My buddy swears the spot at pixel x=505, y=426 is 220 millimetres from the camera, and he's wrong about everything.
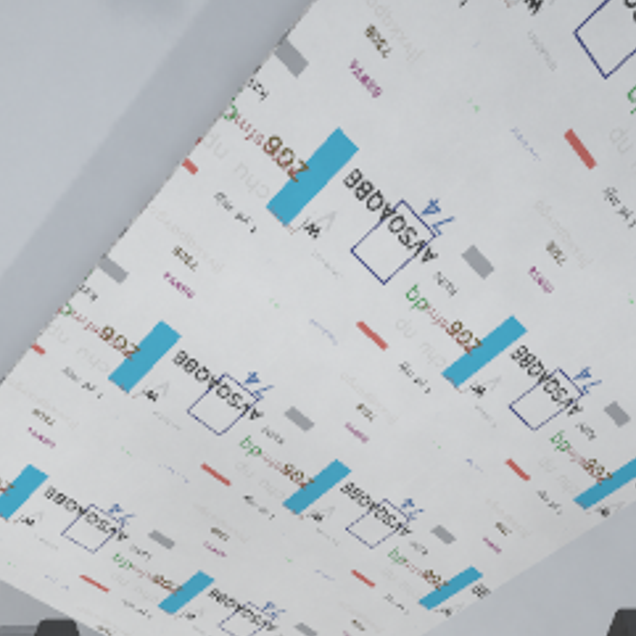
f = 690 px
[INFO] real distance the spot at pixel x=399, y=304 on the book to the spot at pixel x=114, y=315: 71 millimetres
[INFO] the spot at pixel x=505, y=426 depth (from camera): 189 millimetres
